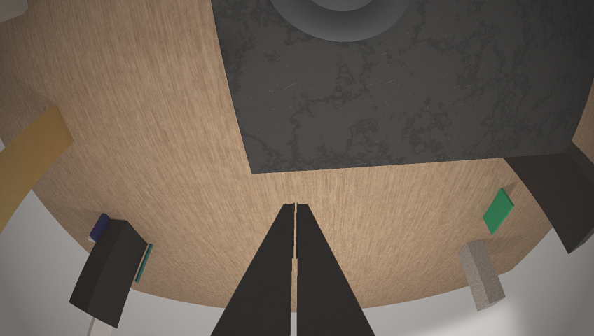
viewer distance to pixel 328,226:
1.907 m.
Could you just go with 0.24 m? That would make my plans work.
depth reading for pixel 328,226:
1.907 m.
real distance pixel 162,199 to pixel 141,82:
1.051 m.
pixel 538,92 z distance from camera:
0.317 m.
